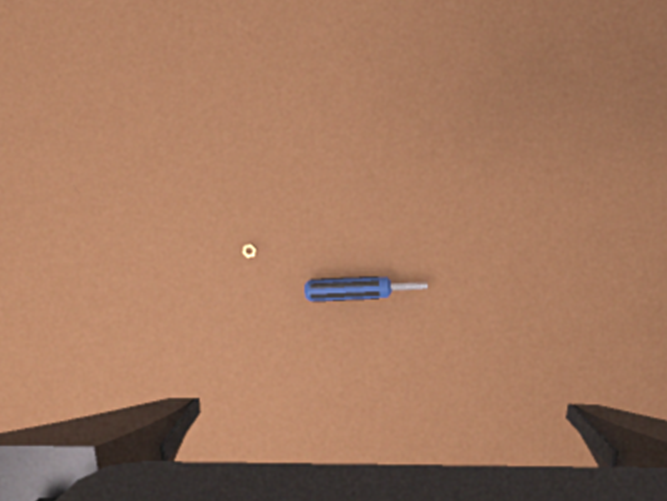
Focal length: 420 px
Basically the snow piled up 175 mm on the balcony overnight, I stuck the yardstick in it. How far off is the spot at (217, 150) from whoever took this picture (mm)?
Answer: 360 mm
